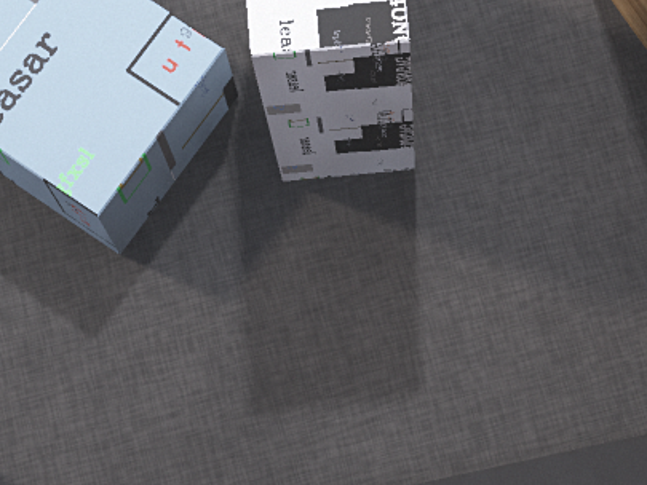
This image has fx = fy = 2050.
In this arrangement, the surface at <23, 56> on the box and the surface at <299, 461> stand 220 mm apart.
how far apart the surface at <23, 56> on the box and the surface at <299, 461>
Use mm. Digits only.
220
